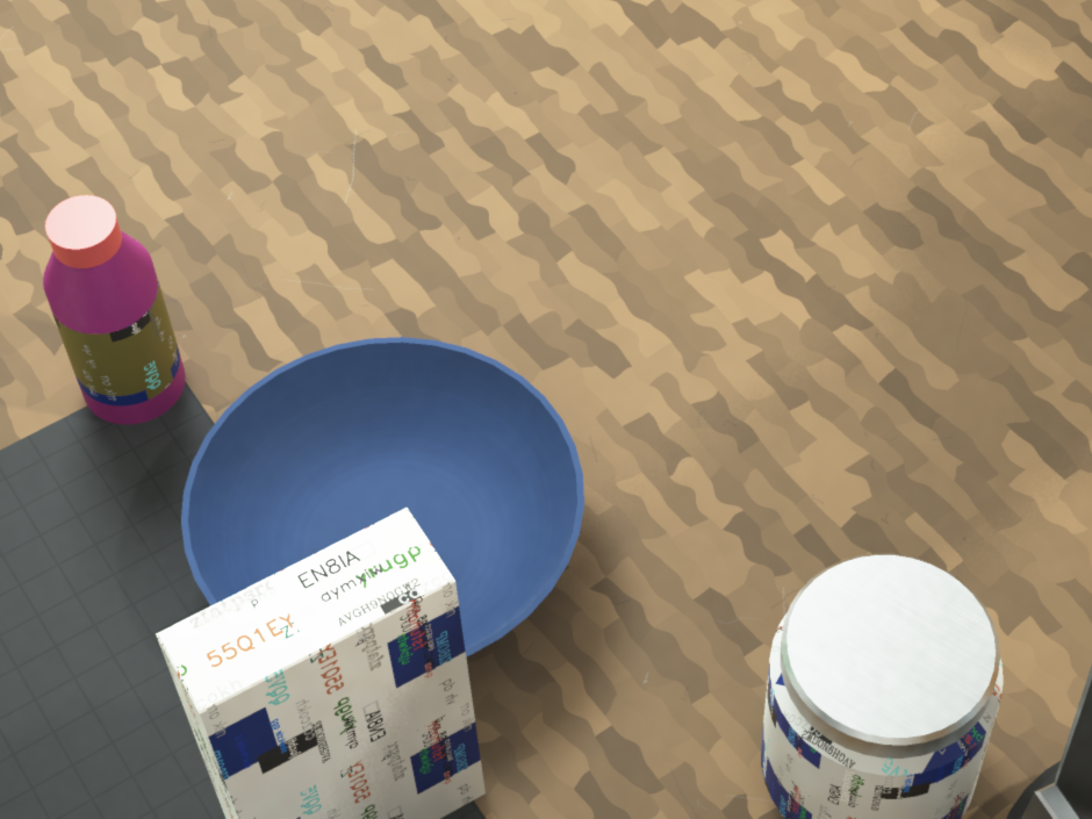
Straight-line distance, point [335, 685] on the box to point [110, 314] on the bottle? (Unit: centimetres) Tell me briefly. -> Somewhere around 25.6 cm.
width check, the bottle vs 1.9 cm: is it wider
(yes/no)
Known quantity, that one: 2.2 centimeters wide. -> Yes
